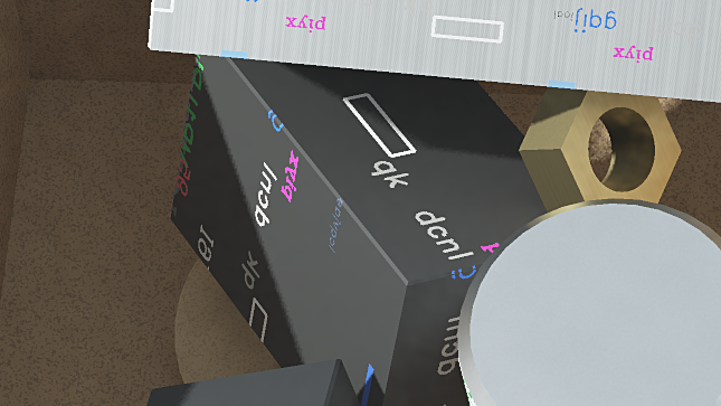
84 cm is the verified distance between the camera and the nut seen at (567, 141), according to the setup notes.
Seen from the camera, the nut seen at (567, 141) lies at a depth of 84 cm.
